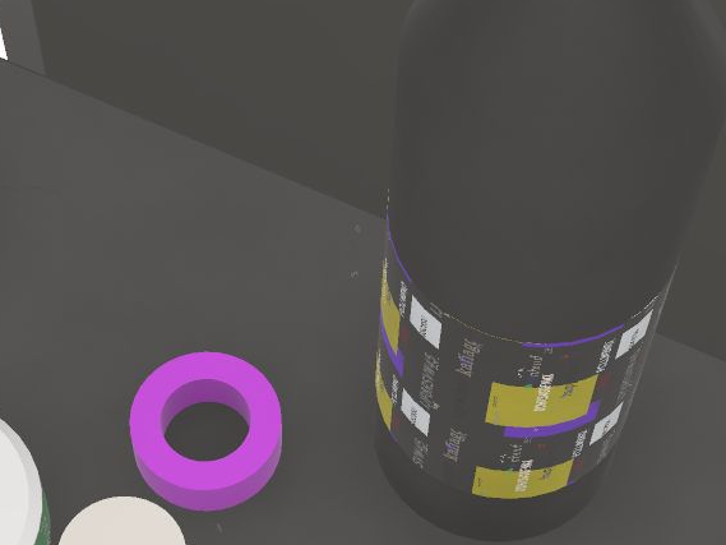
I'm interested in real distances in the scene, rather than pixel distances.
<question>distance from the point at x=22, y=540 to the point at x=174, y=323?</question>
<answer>4.5 inches</answer>
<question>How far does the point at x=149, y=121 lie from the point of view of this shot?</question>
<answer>31.5 inches</answer>
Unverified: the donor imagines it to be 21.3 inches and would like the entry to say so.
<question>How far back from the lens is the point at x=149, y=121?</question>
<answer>31.5 inches</answer>
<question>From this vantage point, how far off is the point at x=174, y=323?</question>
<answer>29.8 inches</answer>
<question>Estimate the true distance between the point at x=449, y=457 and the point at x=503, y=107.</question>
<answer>7.5 inches</answer>
